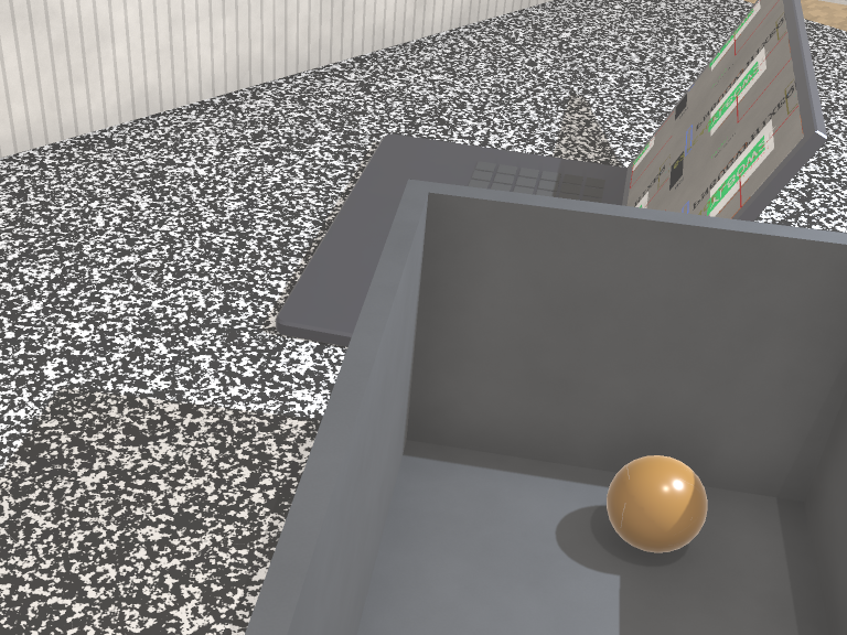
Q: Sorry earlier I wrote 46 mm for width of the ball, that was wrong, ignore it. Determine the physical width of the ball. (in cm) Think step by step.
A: Depth ≈ 58.9 cm
Edge pixels: (621, 468), (691, 538)
Span in the image = √((691 - 621)² + (538 - 468)²) = 99 px
Focal length ≈ 1110 px
True span = depth · span in the image / focal length = 58.9 · 99 / 1110 = 5.3 cm
